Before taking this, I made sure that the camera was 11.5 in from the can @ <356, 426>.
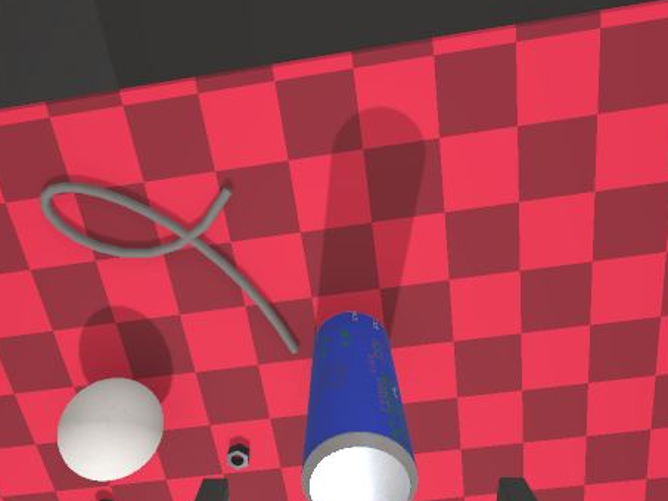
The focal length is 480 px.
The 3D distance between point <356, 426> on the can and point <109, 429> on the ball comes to 9.5 in.
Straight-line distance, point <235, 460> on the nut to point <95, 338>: 7.7 in.
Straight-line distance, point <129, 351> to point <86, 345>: 1.7 in.
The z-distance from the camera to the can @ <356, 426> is 11.5 in.
